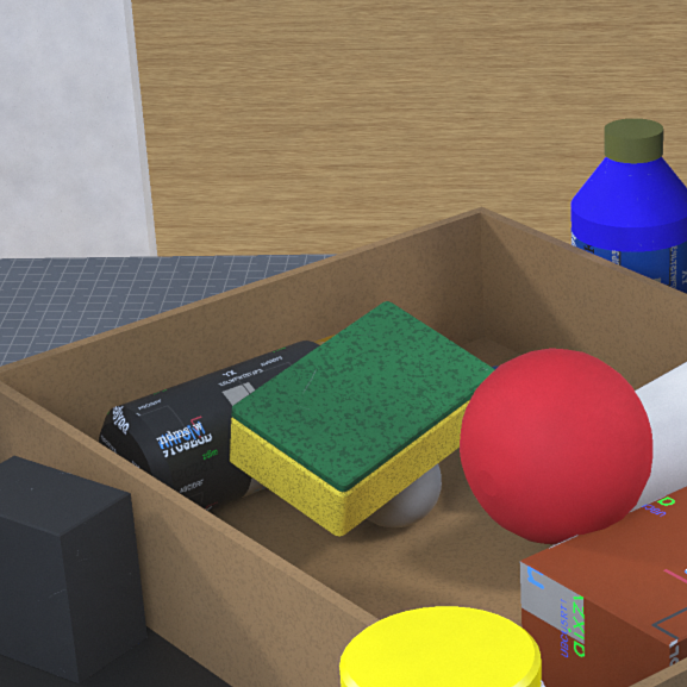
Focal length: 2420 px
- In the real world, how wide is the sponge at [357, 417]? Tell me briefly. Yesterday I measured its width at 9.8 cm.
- The width of the sponge at [357, 417] is 9.8 cm.
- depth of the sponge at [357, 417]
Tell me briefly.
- The distance between the lens and the sponge at [357, 417] is 139.4 cm.
